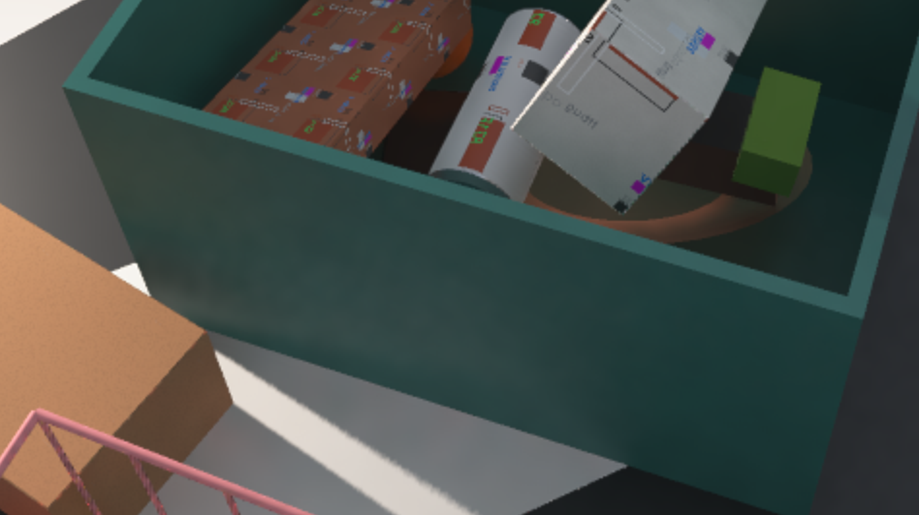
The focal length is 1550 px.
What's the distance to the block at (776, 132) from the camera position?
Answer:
813 mm
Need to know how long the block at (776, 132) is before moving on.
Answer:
64 mm
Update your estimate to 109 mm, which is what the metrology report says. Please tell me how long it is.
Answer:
109 mm
